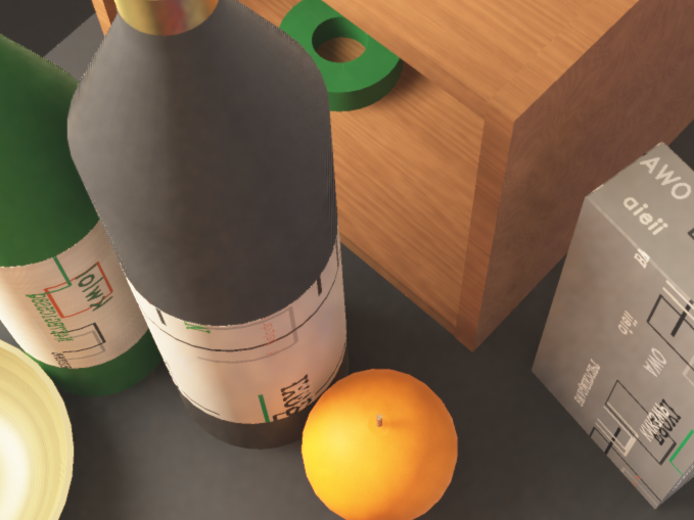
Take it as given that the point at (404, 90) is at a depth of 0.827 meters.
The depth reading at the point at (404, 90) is 0.827 meters.
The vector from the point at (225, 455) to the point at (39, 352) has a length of 0.131 meters.
